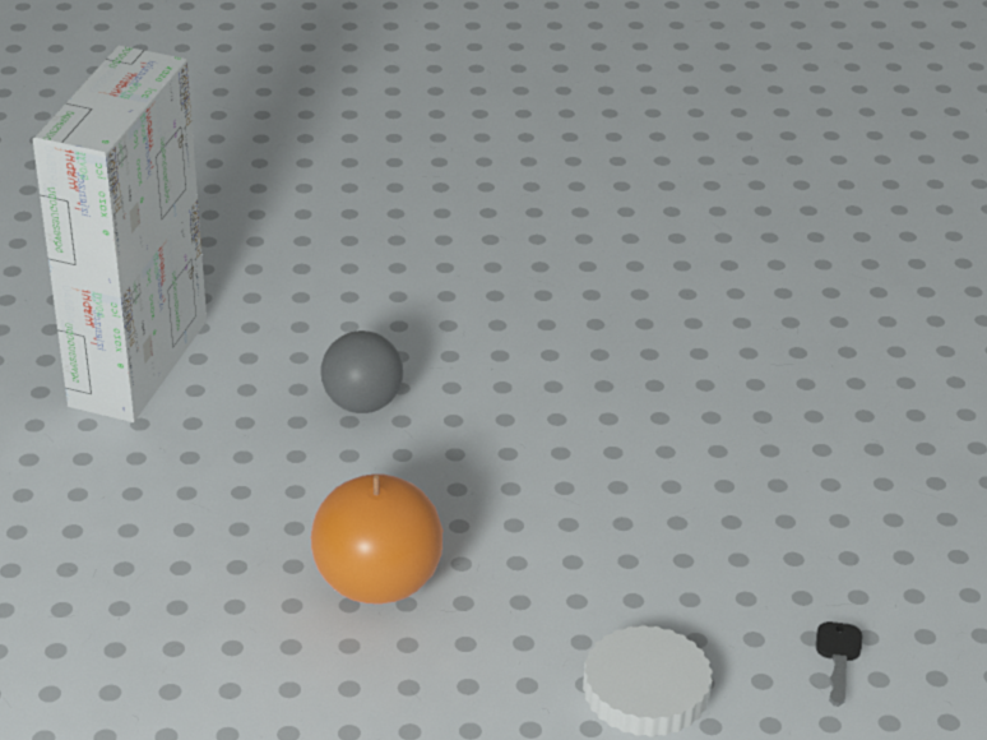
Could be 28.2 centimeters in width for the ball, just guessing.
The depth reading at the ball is 111.6 centimeters.
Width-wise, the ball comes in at 4.1 centimeters.
